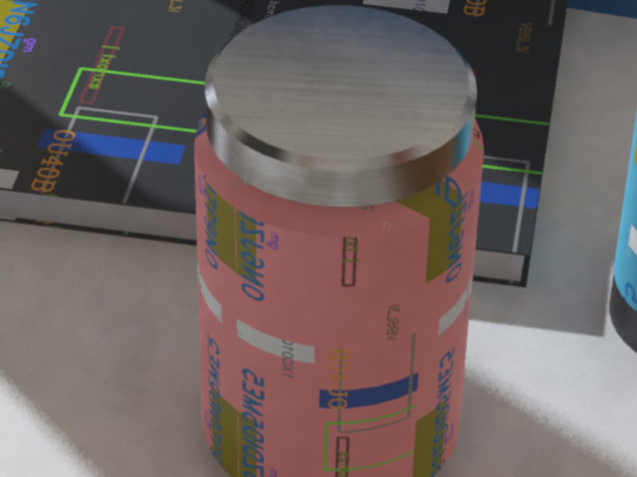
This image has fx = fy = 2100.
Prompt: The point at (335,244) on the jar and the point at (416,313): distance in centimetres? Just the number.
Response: 3.5

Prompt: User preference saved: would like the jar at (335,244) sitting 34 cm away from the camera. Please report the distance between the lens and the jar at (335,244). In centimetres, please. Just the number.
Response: 50.2

